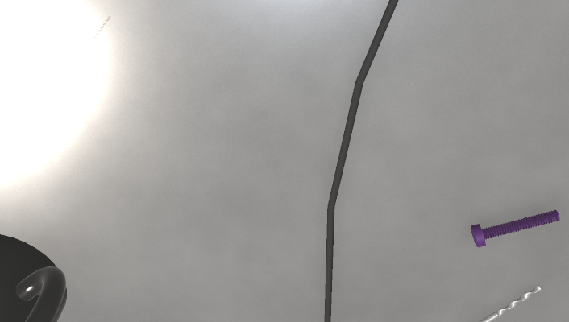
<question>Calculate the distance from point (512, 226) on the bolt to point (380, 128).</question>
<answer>About 8.5 cm apart.</answer>
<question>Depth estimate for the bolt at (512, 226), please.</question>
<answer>About 29 cm.</answer>
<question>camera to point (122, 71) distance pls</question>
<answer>26.1 cm or so.</answer>
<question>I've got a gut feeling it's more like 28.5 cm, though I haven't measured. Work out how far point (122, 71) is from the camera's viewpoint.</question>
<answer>Close to 26.1 cm.</answer>
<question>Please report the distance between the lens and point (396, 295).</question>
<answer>It's 32.4 cm away.</answer>
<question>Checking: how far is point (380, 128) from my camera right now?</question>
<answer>Estimated at 27.3 cm.</answer>
